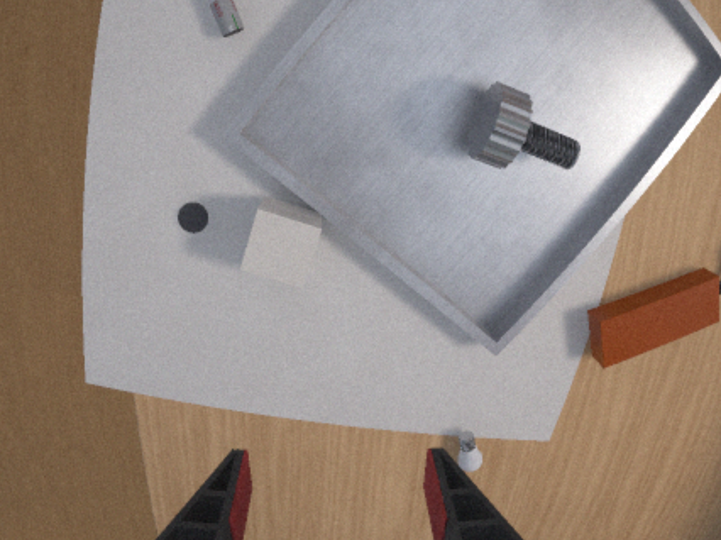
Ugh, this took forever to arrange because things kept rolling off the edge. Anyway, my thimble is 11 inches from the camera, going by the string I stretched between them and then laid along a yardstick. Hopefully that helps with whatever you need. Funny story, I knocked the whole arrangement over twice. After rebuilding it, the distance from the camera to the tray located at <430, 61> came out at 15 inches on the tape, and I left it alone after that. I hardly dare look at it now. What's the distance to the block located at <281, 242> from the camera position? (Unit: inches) The camera is 15 inches from the block located at <281, 242>.
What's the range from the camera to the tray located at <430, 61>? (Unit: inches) The camera is 15 inches from the tray located at <430, 61>.
